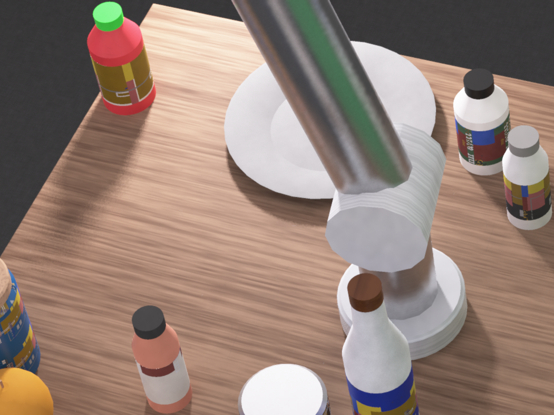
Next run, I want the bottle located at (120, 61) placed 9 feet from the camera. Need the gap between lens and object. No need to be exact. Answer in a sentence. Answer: The camera sees the bottle located at (120, 61) at a depth of 8 feet.
